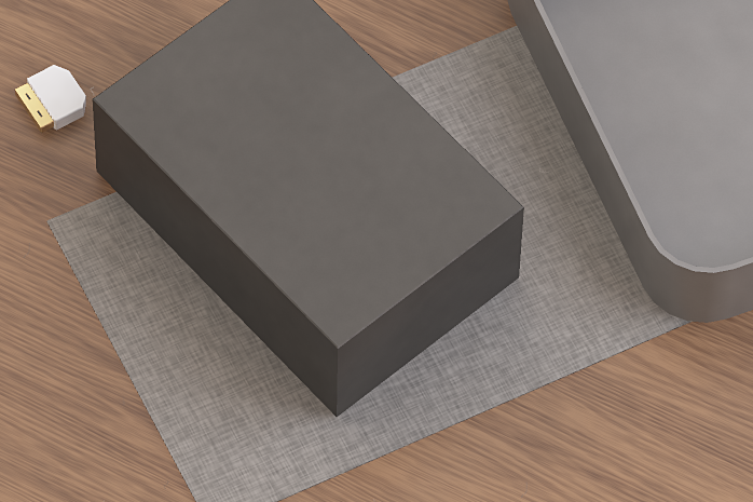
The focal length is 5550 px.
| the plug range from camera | 3.33 meters. |
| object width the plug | 0.03 meters. |
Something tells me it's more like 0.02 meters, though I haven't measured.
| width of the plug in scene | 0.03 meters. |
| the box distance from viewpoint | 3.21 meters. |
